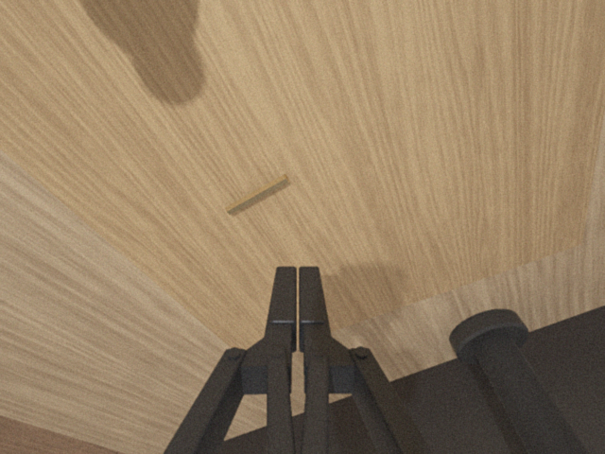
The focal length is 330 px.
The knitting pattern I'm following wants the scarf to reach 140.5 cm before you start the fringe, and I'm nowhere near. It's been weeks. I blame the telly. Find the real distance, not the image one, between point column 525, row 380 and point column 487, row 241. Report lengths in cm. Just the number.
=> 16.3
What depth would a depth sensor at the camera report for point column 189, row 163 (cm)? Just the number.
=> 23.7
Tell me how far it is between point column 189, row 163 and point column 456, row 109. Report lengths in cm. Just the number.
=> 19.2
